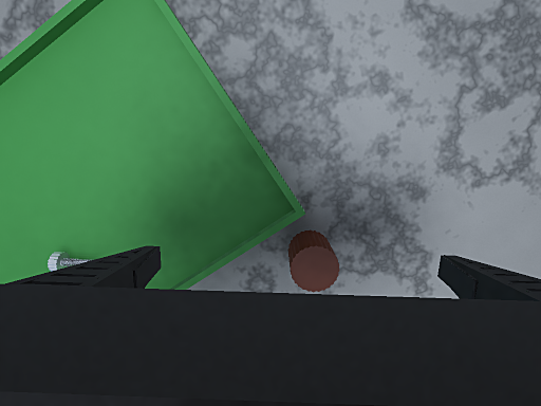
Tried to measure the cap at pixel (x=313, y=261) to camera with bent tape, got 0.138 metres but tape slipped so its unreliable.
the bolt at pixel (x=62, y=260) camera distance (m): 0.176
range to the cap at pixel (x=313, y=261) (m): 0.156
